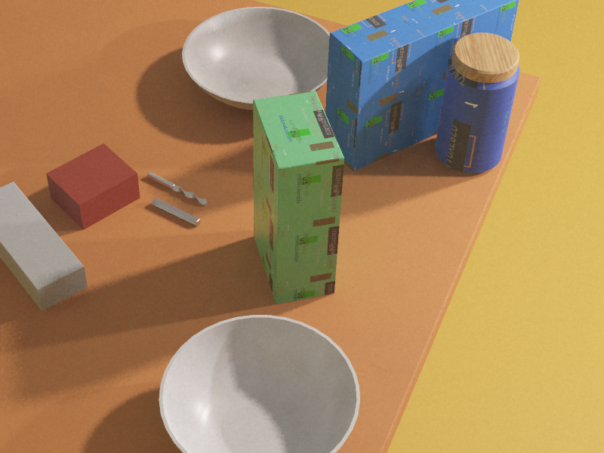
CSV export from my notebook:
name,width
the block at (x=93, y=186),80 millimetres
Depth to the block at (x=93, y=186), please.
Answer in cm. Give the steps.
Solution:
Physical size ≈ 8.0 cm (from the question)
Edges: (58, 205), (128, 165)
Size in the image = √((128 − 58)² + (205 − 165)²) = 81 px
Focal length ≈ 1120 px
Distance = focal length × physical size ÷ size in the image = 1120 × 8.0 ÷ 81 = 110.6 cm
